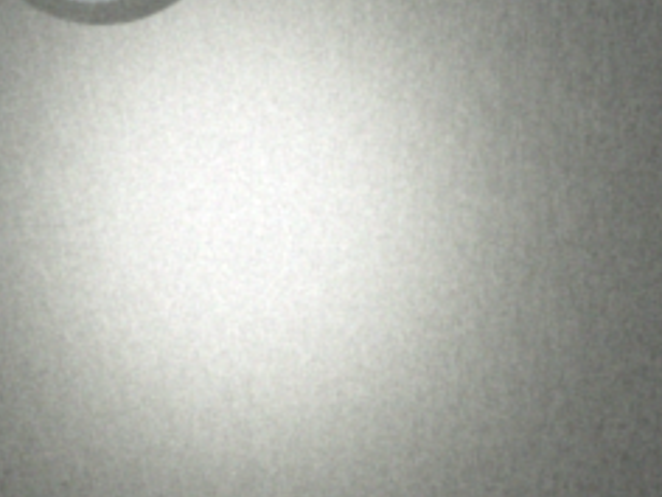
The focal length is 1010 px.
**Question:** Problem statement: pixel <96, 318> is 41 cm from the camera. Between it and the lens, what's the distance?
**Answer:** 41 cm

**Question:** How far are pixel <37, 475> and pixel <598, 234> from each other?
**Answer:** 26.3 cm

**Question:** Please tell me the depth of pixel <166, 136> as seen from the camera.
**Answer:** 37.9 cm

